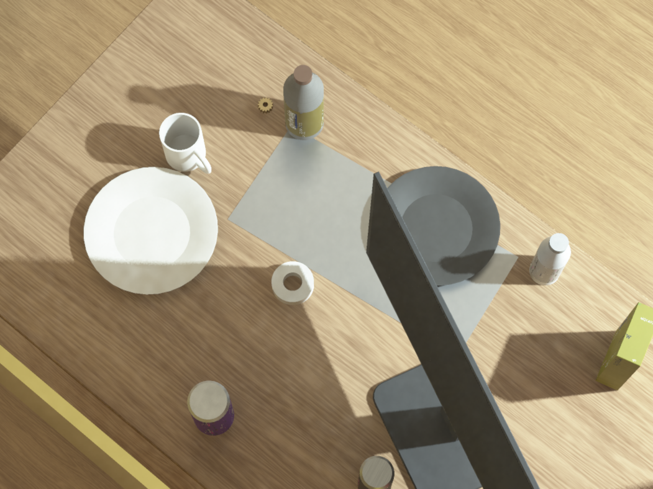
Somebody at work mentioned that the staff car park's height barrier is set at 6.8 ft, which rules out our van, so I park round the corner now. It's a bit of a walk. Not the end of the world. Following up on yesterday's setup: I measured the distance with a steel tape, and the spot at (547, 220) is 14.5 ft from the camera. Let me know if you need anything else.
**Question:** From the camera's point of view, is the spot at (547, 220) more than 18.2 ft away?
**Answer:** no

